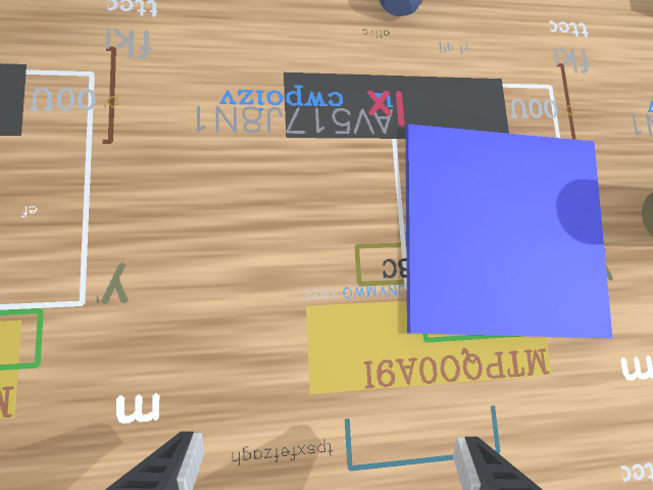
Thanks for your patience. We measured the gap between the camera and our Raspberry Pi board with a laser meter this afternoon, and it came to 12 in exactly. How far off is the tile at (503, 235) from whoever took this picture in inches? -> About 7.2 in.
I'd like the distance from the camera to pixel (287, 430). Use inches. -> About 6.3 in.
